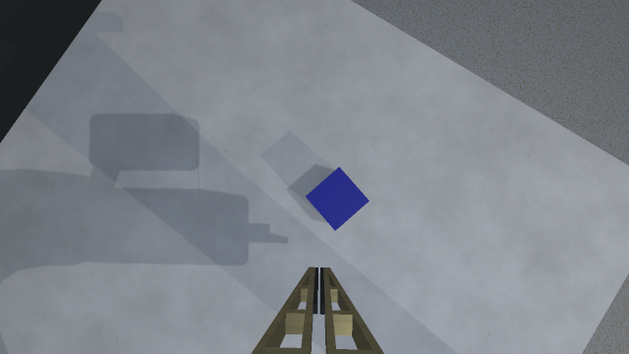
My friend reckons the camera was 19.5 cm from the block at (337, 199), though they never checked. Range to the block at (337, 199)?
16.8 cm

